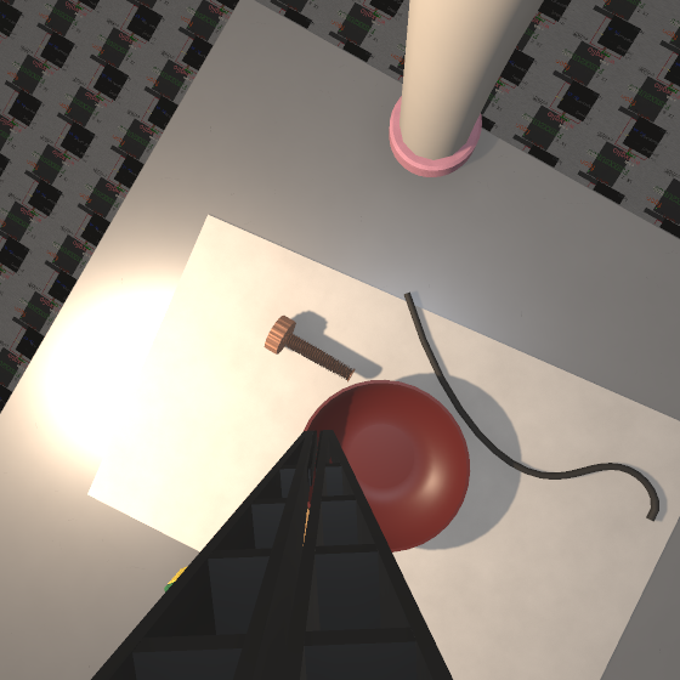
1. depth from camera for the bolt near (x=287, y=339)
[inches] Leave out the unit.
17.5
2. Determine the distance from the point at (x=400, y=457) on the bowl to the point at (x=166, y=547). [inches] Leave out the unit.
10.7
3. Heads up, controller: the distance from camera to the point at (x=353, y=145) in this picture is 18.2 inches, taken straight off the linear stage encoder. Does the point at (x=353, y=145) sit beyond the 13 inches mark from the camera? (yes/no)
Yes.
